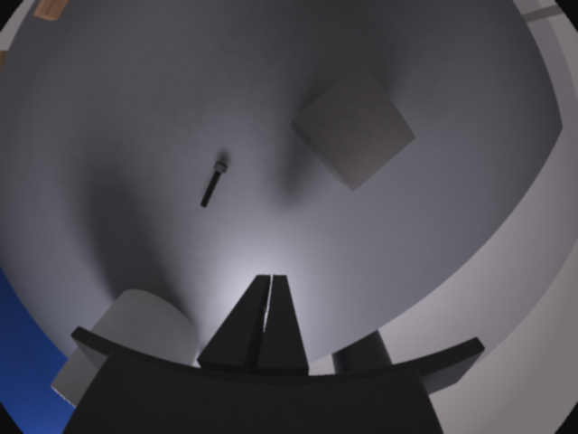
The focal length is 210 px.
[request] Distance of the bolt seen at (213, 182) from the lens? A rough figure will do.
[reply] 10 cm
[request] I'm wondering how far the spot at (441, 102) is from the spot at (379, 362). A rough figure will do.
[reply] 30 cm
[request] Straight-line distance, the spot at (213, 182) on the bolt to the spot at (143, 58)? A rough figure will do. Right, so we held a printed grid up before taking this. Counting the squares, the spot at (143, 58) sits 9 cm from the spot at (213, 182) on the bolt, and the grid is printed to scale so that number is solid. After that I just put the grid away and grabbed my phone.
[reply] 9 cm
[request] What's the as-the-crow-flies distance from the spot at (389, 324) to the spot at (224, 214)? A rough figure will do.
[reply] 167 cm
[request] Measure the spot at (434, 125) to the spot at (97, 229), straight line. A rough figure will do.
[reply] 23 cm
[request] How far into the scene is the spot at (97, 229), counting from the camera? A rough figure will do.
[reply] 11 cm
